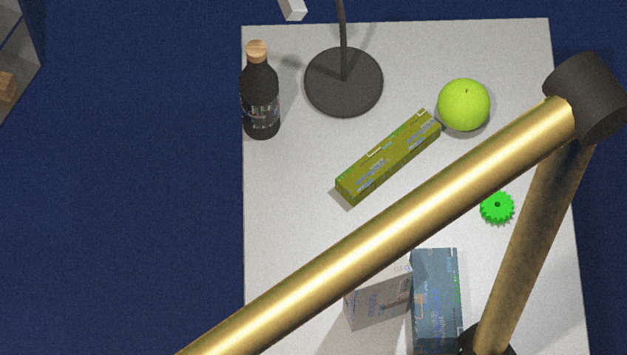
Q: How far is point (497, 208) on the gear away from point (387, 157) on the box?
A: 0.18 metres
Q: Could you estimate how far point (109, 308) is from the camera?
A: 2.81 metres
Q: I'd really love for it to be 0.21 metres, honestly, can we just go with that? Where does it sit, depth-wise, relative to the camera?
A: 2.81 metres
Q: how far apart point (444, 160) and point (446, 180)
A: 0.89 metres
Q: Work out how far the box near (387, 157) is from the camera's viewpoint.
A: 2.1 metres
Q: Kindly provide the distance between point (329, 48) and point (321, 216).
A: 0.29 metres
